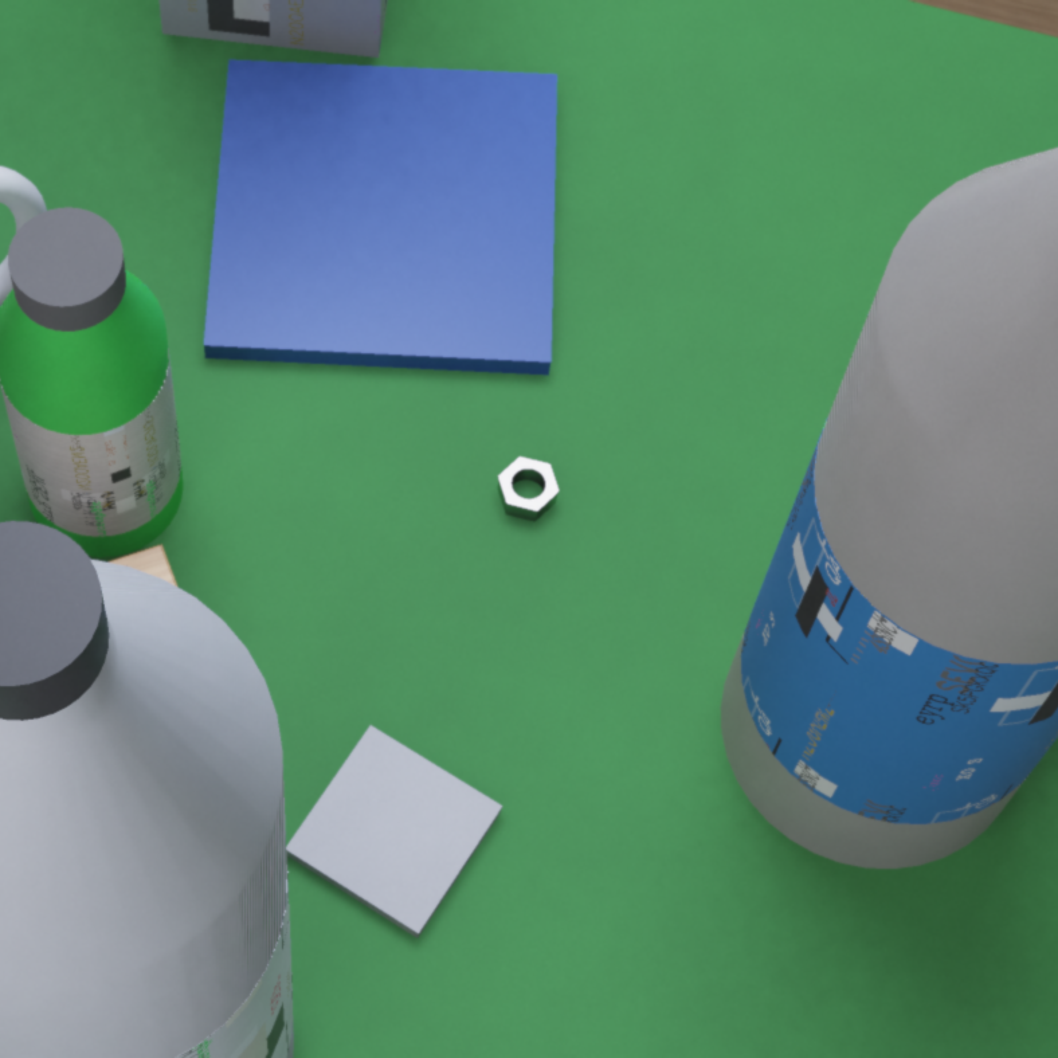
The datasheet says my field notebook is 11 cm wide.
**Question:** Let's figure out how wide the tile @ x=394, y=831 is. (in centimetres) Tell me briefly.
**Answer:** Somewhere near 4.5 cm.

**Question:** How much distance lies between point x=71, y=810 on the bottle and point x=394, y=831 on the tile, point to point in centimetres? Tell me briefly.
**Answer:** Just about 28.6 cm.

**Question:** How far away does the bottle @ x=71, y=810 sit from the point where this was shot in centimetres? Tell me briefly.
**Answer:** Its depth is about 44.5 cm.

